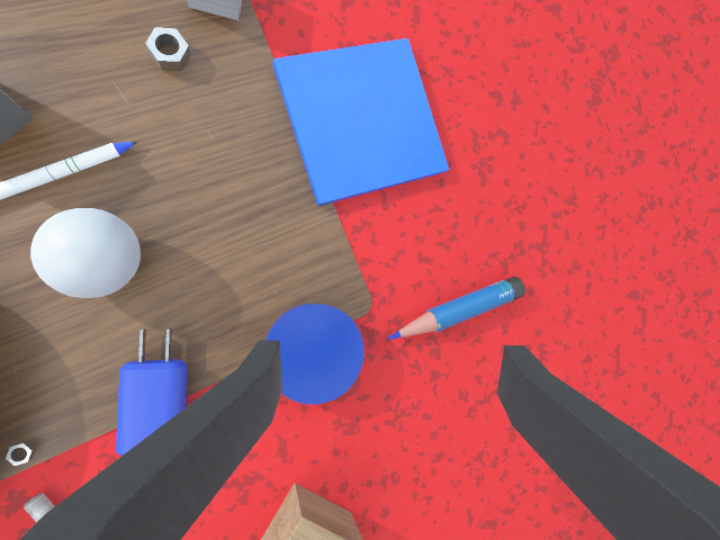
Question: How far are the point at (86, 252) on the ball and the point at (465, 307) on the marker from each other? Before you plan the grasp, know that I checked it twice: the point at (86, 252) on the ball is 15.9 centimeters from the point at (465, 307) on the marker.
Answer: According to the information above, 15.9 centimeters.

